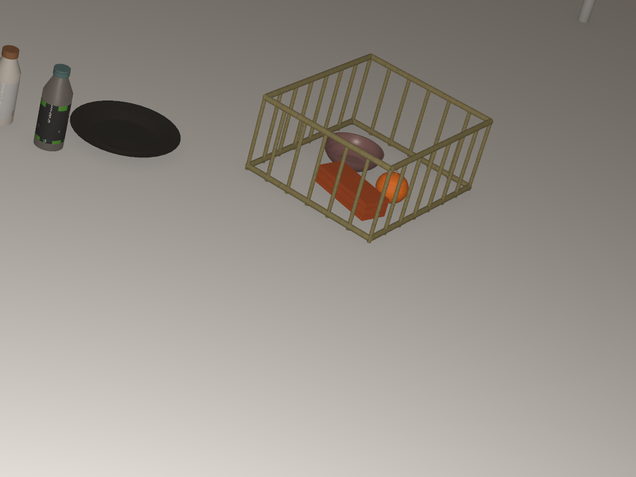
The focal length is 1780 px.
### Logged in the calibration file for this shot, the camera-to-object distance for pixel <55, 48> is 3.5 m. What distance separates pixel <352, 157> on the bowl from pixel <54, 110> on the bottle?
about 0.6 m

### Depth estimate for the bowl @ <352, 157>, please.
about 3.4 m

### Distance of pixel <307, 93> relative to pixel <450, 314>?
about 0.56 m

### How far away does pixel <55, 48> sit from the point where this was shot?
3.5 m

